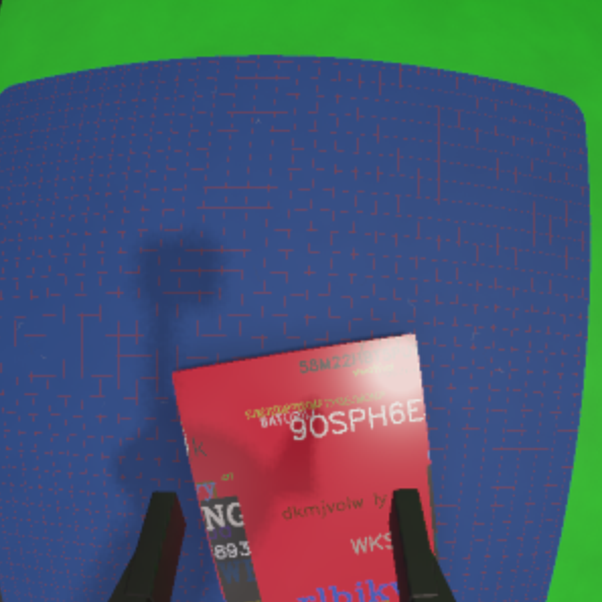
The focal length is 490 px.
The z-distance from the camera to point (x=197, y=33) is 25.8 centimeters.
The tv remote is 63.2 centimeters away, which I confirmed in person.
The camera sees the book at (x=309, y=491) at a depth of 22.7 centimeters.
